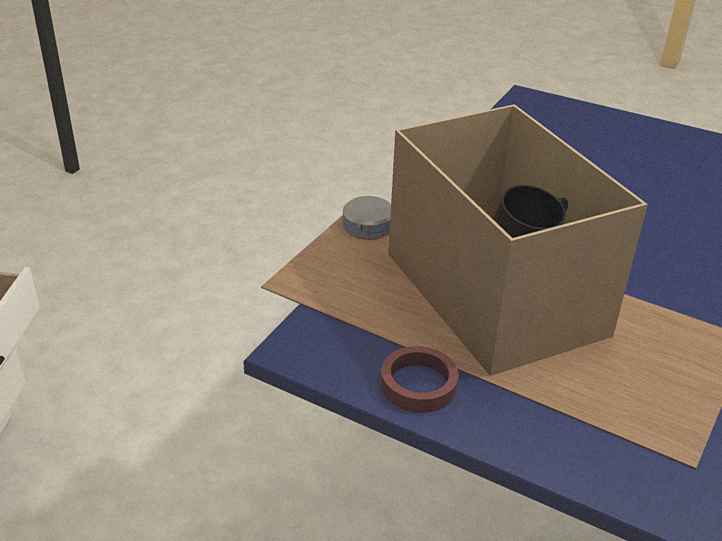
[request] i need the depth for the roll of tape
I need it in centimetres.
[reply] About 112.8 cm.
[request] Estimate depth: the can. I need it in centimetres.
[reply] About 143.1 cm.
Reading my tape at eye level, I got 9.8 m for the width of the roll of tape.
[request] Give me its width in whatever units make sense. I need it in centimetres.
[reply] That 9.8 m doesn't fit this picture. I'd estimate 9.8 cm.
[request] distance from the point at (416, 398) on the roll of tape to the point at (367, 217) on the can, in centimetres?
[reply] About 39.3 cm.
